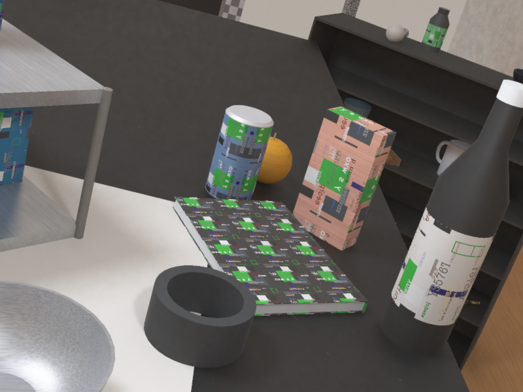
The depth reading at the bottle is 30.9 inches.
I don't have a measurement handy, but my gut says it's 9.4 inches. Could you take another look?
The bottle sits 30.9 inches from the camera.
